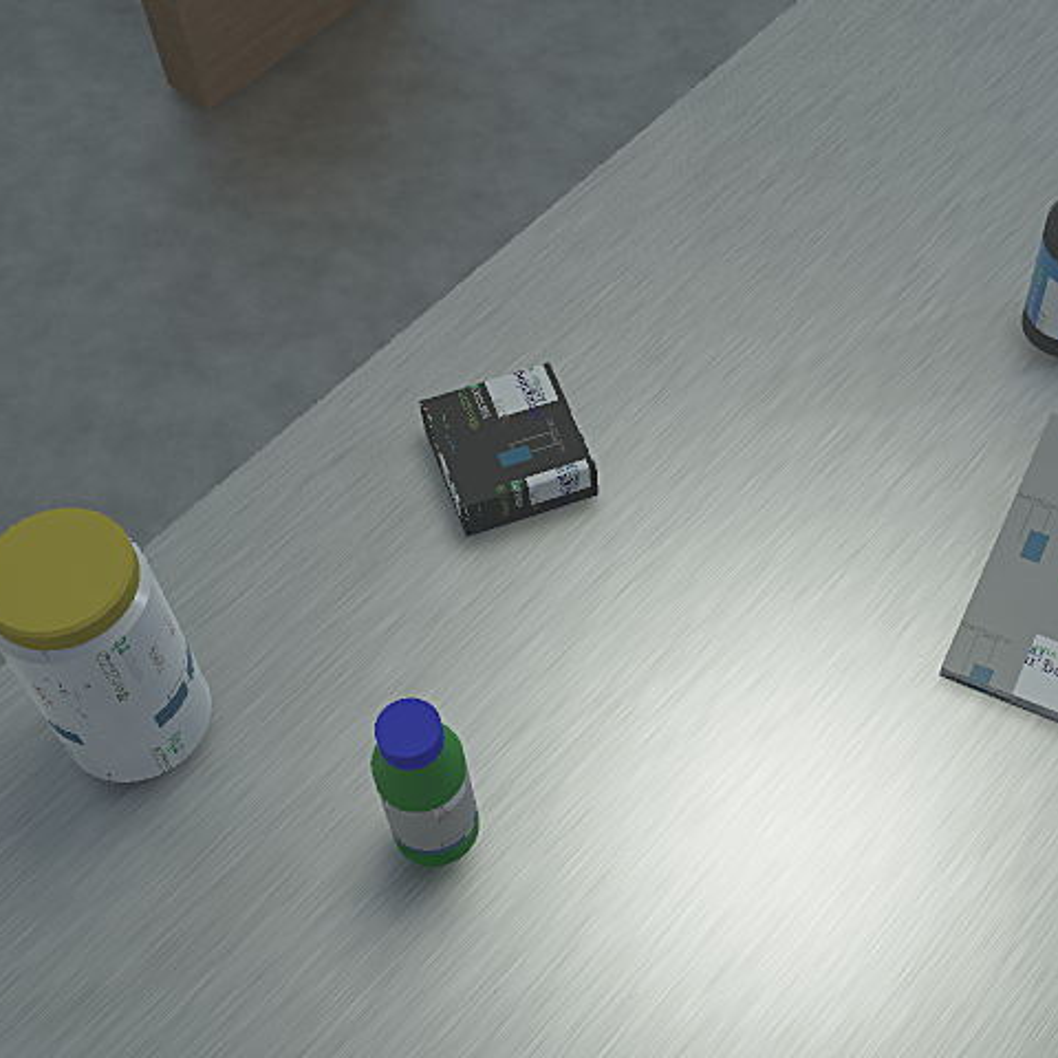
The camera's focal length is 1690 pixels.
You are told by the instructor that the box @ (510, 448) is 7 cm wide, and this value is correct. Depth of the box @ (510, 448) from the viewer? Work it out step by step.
True span = 7.0 cm (your figure)
Edge pixels: (442, 469), (577, 426)
Apparent span = sqrt((577 - 442)**2 + (469 - 426)**2) = 142 px
Distance = focal length * true span / apparent span = 1690 * 7.0 / 142 = 83.3 cm
